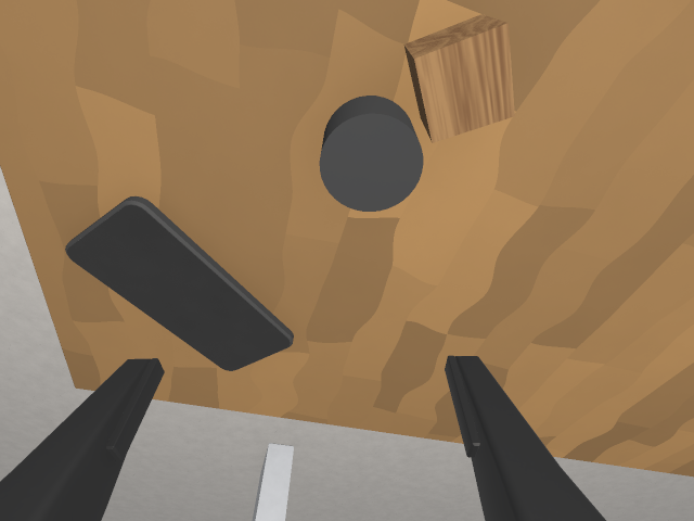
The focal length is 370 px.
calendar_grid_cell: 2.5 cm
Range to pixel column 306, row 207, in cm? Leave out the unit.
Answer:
21.4
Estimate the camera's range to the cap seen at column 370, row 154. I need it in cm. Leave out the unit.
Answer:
16.4
